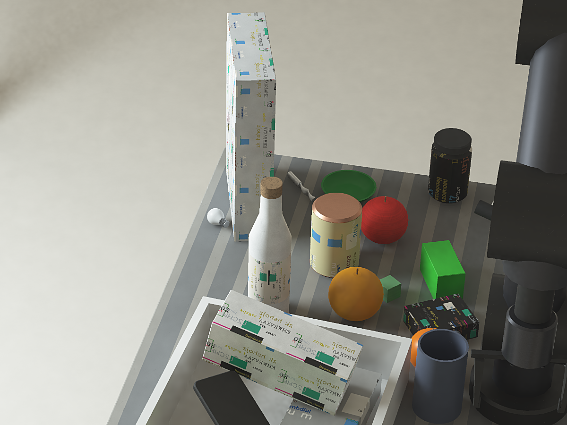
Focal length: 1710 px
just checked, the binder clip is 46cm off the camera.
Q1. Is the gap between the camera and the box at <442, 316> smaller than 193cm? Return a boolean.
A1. false

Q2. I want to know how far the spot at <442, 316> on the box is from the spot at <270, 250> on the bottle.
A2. about 27cm

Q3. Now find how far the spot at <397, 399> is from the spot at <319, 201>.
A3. about 37cm

